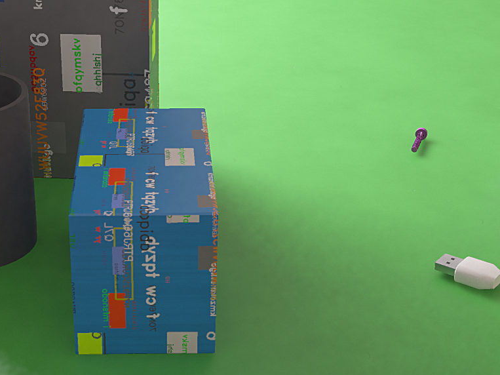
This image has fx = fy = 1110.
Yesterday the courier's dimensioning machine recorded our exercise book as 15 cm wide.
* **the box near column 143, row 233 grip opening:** 6 cm.
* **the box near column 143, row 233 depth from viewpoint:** 47 cm.
